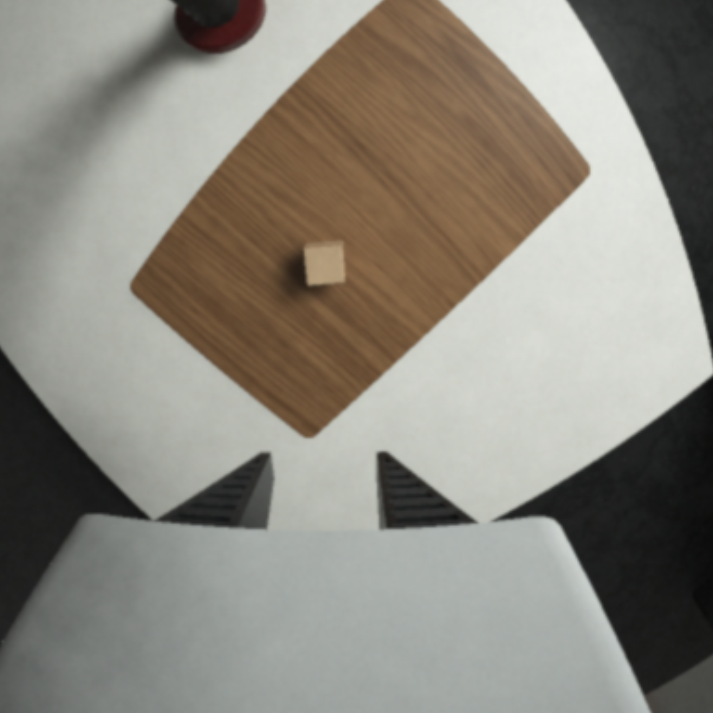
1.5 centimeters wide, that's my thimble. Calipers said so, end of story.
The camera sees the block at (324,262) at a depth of 40 centimeters.
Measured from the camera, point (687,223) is 104 centimeters away.
